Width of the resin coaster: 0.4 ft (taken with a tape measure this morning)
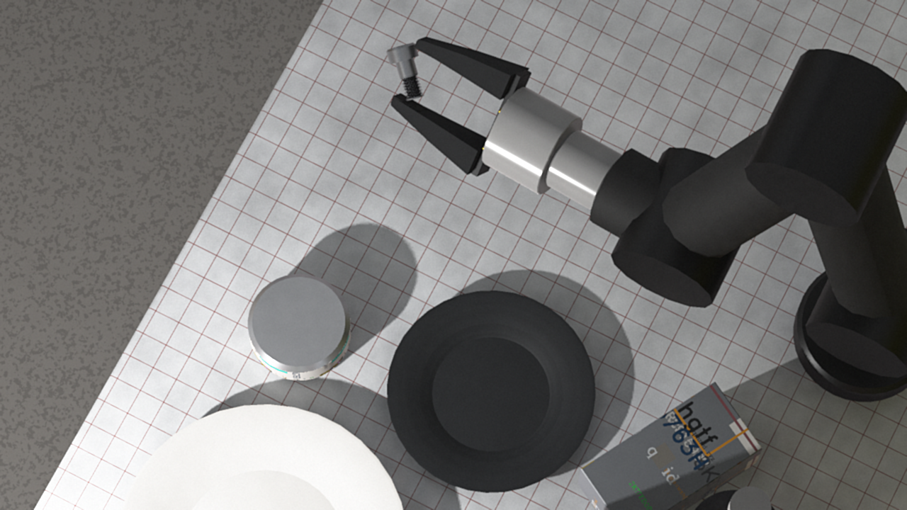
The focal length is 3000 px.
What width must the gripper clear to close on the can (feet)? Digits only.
0.3
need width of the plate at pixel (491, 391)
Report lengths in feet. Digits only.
0.6
